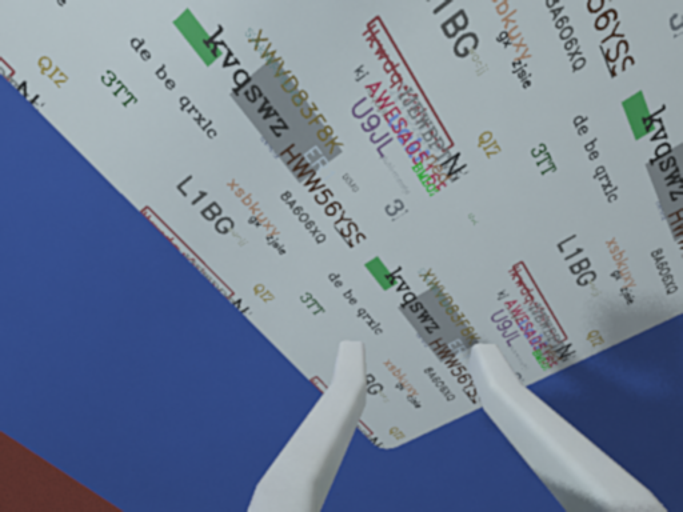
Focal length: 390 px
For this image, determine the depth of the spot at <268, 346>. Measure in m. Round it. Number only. 0.28
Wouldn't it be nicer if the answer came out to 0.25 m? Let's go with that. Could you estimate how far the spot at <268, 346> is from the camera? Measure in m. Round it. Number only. 0.28
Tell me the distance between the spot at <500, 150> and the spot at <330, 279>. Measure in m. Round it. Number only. 0.13
